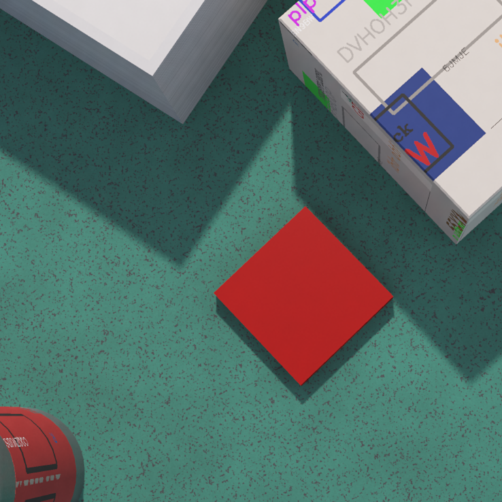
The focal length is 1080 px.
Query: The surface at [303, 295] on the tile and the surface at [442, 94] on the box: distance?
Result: Approximately 4.5 in.
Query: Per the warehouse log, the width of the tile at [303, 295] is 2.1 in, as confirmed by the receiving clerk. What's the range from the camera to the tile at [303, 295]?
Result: 17.9 in from the camera.
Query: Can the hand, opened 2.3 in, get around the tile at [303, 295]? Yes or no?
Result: yes
